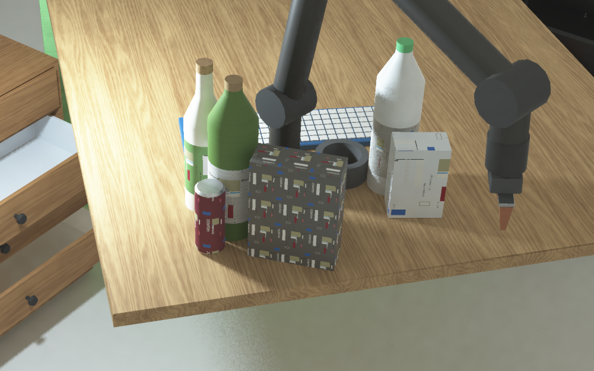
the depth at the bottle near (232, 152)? 1.9 m
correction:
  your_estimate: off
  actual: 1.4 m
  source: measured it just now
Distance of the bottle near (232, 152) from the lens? 1.4 m
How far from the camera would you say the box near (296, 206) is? 1.4 m
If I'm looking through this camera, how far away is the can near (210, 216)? 1.4 m
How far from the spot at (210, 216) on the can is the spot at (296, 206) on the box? 0.1 m
